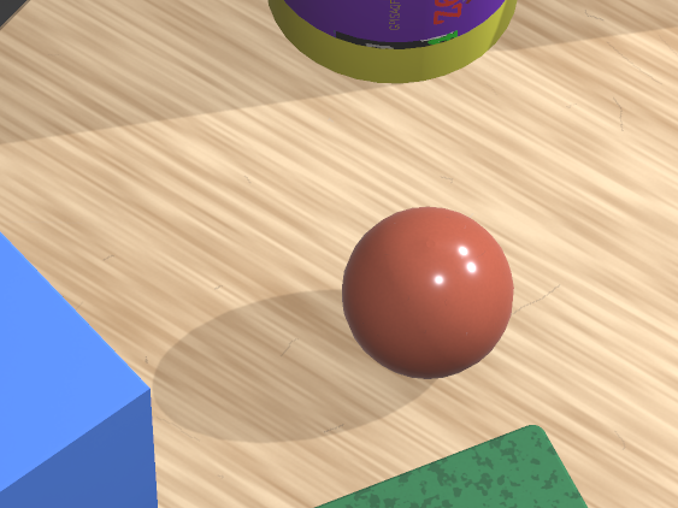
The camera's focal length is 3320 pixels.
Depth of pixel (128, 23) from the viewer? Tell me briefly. It's roughly 900mm from the lens.
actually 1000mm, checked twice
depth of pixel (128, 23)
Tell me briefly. The answer is 1000mm.
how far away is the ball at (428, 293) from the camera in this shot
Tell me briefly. Depth: 893mm.
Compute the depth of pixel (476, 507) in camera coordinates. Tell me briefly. 871mm.
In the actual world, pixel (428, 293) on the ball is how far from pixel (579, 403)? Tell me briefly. Straight line: 62mm.
